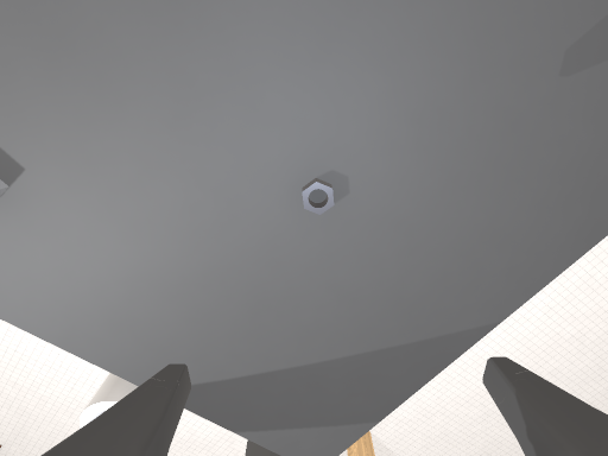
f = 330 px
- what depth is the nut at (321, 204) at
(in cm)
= 28.3
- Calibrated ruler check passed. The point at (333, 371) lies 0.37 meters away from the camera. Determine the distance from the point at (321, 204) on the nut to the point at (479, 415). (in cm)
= 187.8
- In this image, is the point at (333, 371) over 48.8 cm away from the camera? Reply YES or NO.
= NO
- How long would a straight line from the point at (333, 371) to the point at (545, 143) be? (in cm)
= 30.5
